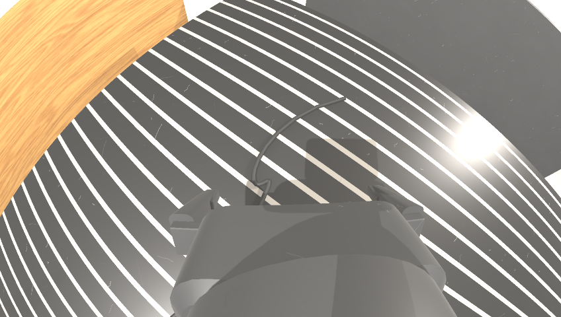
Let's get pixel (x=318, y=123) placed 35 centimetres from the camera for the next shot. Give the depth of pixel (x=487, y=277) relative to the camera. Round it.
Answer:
Around 20 centimetres.
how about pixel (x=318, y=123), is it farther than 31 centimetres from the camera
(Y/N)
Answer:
N.
